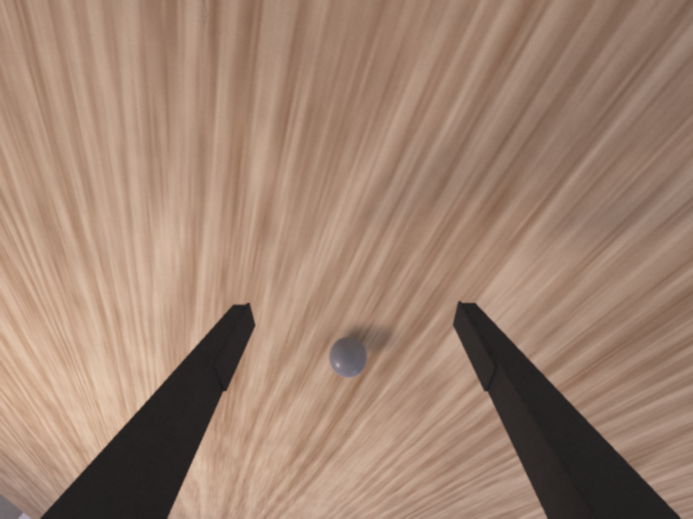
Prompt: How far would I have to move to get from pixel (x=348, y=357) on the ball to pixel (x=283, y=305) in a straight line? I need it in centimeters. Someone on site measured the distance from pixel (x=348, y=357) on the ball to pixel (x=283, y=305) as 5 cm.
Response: Straight line: 5 cm.

